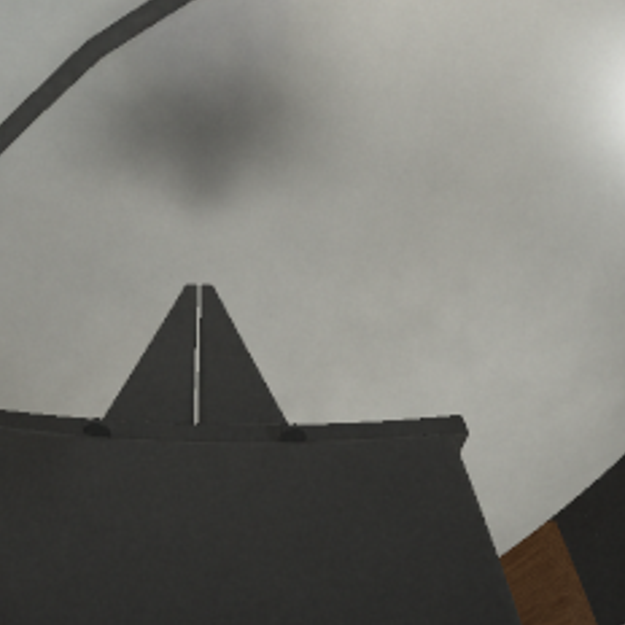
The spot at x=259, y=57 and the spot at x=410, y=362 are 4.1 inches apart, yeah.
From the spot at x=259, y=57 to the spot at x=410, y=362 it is 4.1 inches.
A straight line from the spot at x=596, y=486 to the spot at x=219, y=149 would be 80 inches long.
